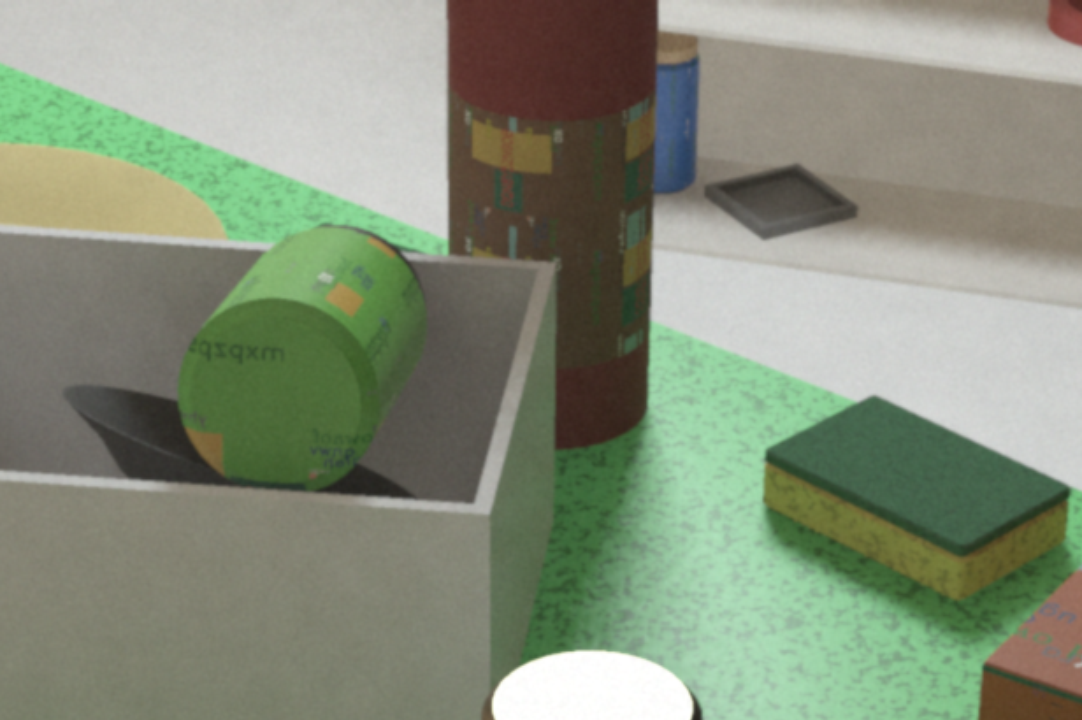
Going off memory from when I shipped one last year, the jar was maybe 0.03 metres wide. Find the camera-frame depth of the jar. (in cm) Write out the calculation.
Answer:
Actual size ≈ 7.1 cm
Edges: (229, 296), (384, 420)
Size in pixels = √((384 − 229)² + (420 − 296)²) = 198 px
Focal length ≈ 3680 px
Depth = focal length × actual size / size in pixels = 3680 × 7.1 / 198 = 132.0 cm
